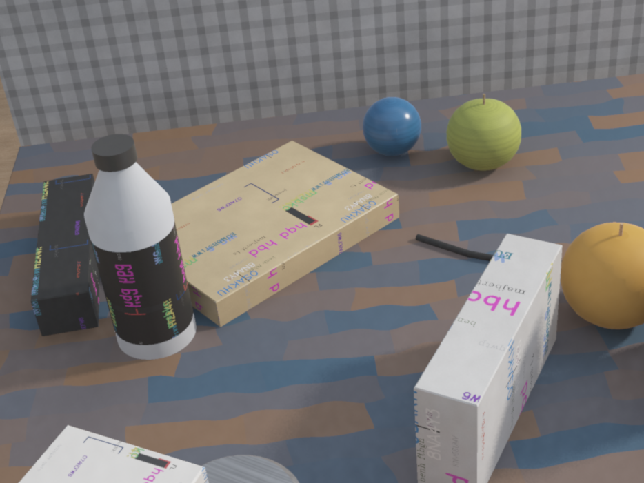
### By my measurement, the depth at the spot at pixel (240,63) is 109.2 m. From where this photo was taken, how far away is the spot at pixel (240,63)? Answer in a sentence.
109.2 m can't be right. It looks like about 109.2 centimetres.

